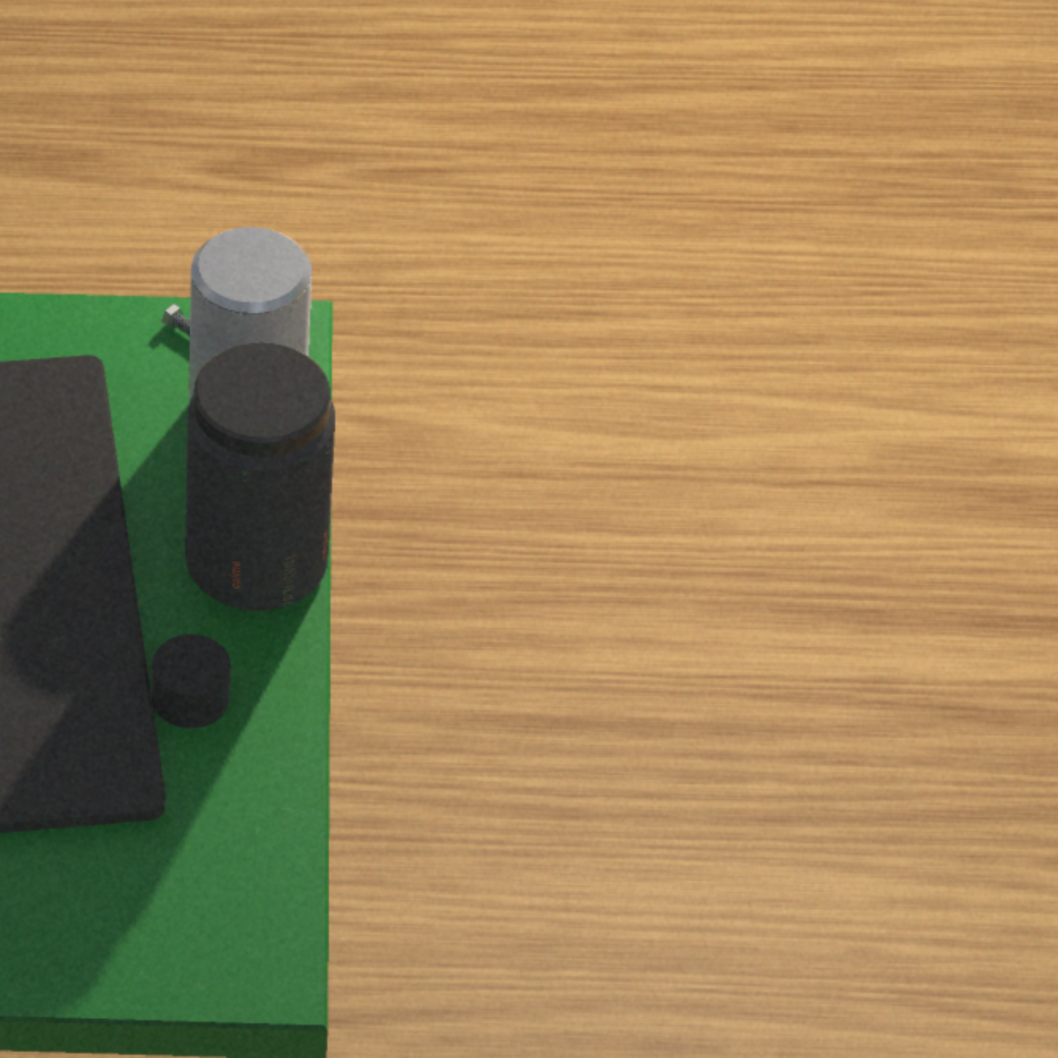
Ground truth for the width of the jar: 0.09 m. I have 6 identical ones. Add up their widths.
0.54 m
